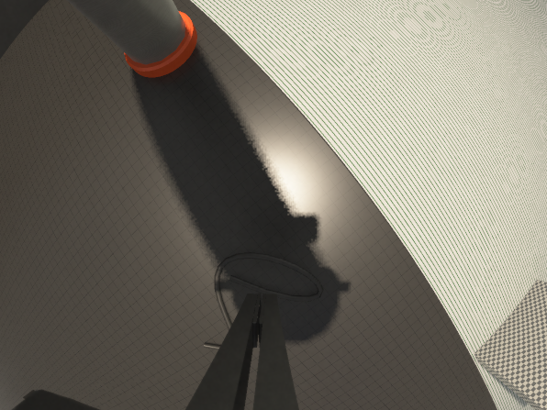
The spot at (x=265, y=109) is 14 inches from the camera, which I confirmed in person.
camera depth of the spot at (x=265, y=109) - 14 inches.
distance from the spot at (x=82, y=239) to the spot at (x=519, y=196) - 85.2 inches.
